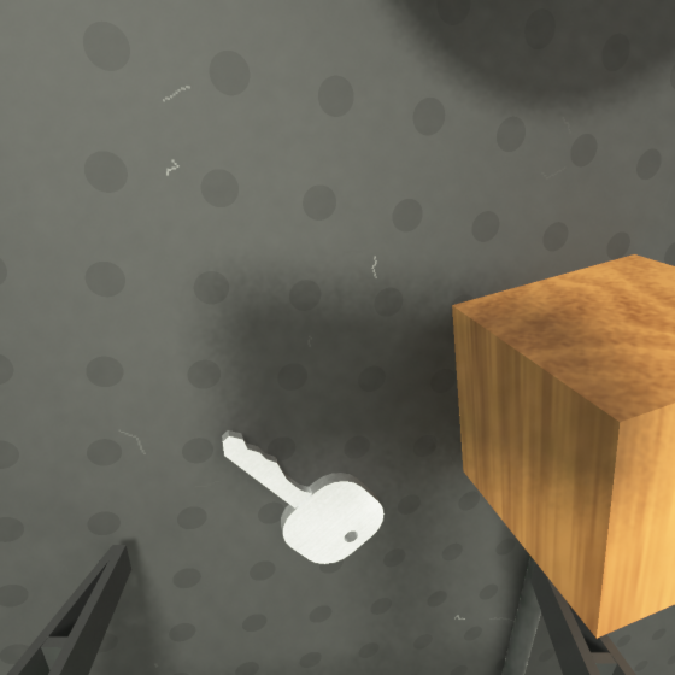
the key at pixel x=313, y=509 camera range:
12.7 cm.
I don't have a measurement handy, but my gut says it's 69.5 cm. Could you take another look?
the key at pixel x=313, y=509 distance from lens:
12.7 cm.
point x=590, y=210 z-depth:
11.9 cm.
